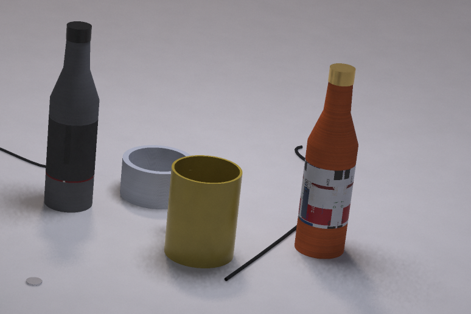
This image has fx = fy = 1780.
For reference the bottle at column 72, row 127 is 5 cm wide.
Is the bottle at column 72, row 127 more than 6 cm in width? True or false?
false

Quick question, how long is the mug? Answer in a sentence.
The span of the mug along its longest direction is 11 cm.

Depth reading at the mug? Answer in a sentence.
The camera depth at the mug is 172 cm.

